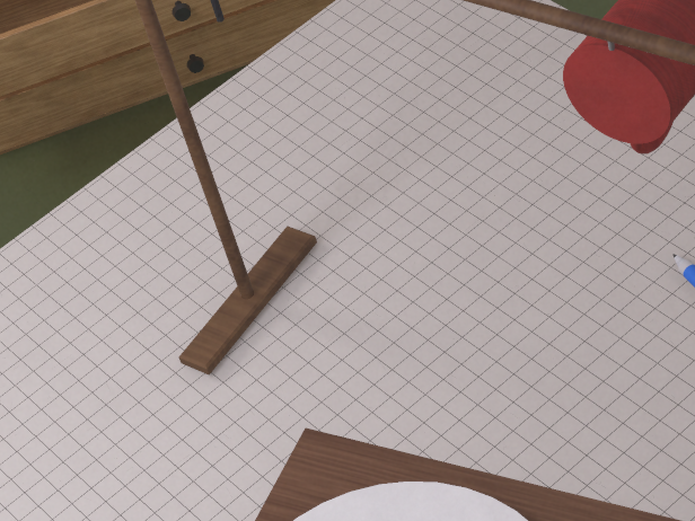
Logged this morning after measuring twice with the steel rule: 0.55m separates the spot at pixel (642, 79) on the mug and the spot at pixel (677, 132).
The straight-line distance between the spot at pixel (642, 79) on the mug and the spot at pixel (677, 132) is 0.55m.
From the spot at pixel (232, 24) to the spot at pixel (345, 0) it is 1.31m.
